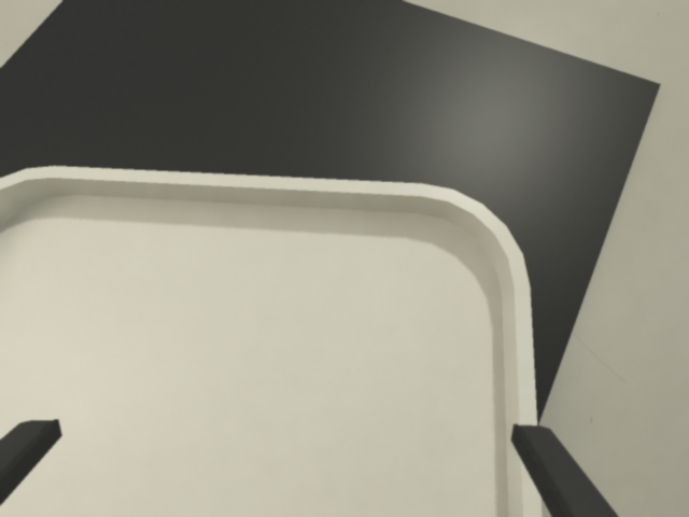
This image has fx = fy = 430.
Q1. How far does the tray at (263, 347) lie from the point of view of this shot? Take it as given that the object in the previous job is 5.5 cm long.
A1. 19.4 cm

